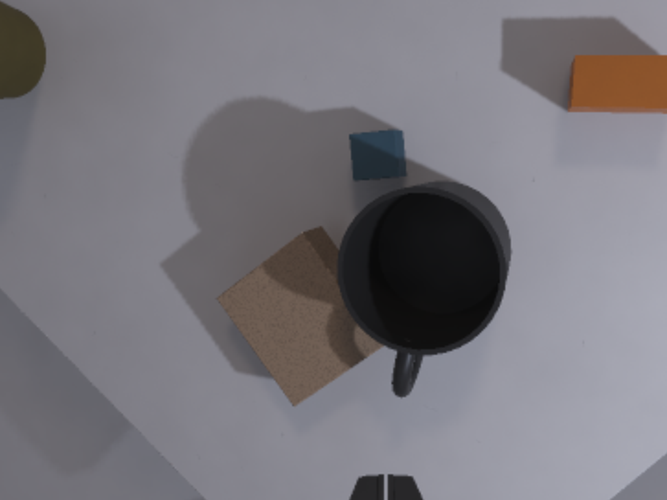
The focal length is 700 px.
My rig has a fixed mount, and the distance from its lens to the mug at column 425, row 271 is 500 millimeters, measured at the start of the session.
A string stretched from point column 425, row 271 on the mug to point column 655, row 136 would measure 178 millimeters.
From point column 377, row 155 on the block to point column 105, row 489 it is 1415 millimeters.
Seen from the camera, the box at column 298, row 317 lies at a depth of 485 millimeters.
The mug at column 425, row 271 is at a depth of 500 millimeters.
